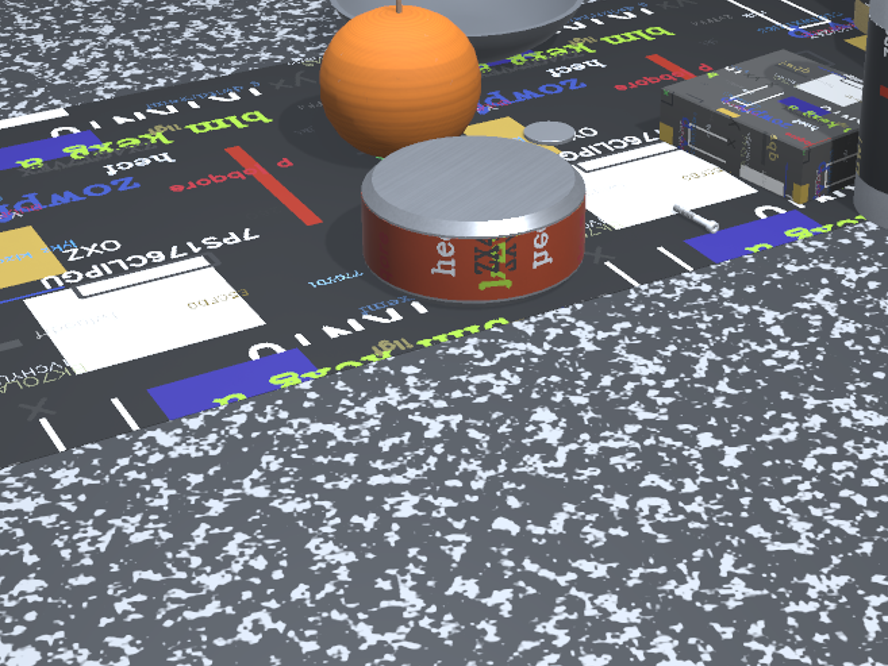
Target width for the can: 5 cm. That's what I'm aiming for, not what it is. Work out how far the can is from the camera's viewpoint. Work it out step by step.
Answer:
Real size ≈ 8.2 cm
Edges: (362, 221), (584, 221)
Size in pixels = 584 − 362 = 222 px
Focal length ≈ 1870 px
Distance from the camera = focal length × real size / size in pixels = 1870 × 8.2 / 222 = 69.1 cm
